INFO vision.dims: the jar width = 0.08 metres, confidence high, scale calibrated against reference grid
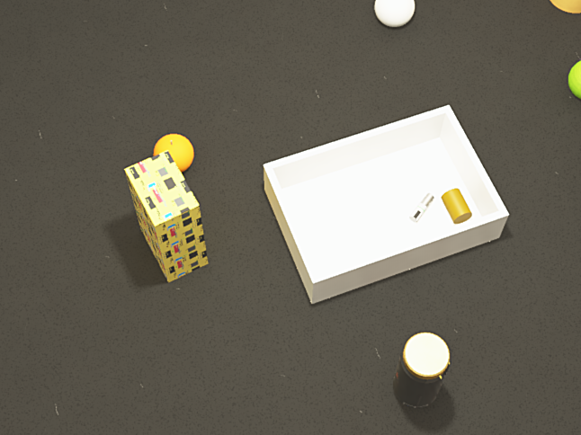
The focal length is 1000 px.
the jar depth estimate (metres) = 1.68
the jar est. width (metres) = 0.08
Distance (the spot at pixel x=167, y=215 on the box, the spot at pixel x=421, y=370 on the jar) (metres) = 0.51
